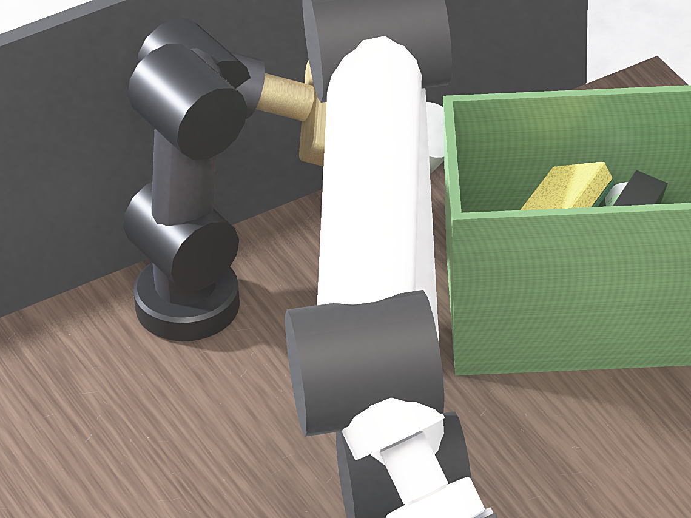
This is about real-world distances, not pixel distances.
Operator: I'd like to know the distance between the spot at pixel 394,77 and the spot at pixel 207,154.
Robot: As the crow flies, the spot at pixel 394,77 to the spot at pixel 207,154 is 0.58 m.
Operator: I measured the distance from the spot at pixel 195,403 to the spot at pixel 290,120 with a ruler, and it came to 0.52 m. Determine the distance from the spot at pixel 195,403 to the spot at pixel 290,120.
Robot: The direct distance between the spot at pixel 195,403 and the spot at pixel 290,120 works out to 0.52 m.
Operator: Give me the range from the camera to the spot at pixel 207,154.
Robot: Seen from the camera, the spot at pixel 207,154 lies at a depth of 3.45 m.
